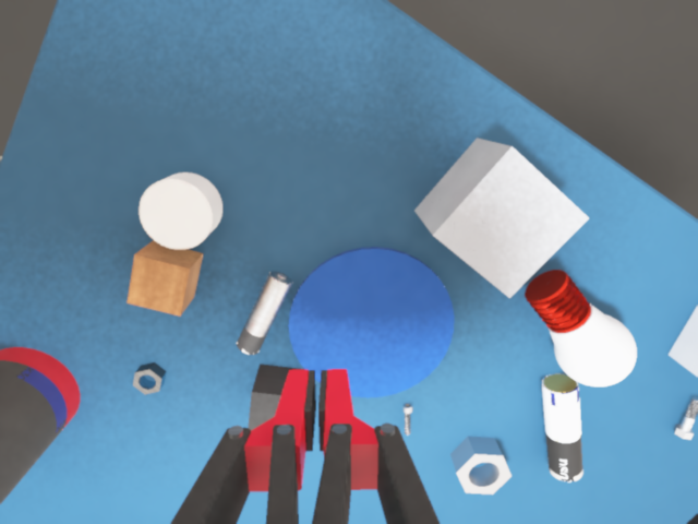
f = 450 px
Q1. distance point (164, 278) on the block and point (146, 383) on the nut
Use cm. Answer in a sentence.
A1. The distance is about 8.8cm.

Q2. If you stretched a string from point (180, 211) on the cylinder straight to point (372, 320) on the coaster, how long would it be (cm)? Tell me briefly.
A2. Around 12.3cm, point to point.

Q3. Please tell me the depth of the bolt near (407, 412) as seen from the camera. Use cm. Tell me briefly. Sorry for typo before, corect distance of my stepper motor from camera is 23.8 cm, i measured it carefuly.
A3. Looks like 29cm.

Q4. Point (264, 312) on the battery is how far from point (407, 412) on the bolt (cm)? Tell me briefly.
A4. About 11.4cm.

